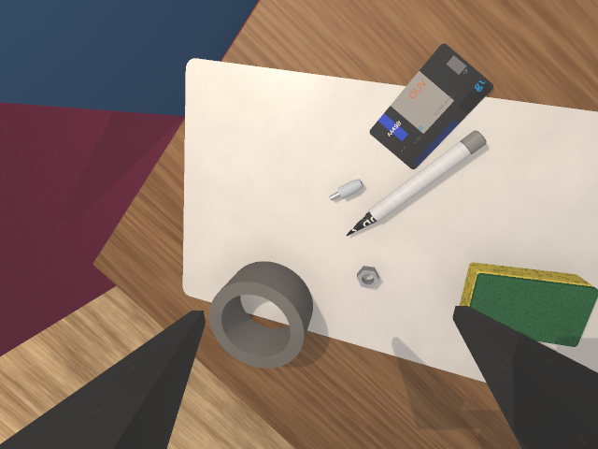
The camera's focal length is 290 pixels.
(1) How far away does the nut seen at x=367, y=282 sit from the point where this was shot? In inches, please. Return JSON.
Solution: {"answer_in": 11.7}
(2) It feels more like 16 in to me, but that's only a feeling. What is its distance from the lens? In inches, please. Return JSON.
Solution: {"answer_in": 11.7}
